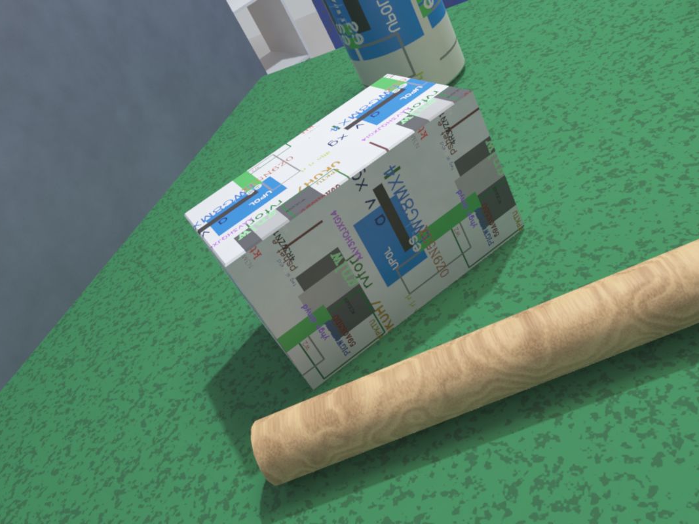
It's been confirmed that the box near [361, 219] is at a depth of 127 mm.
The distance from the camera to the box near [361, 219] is 127 mm.
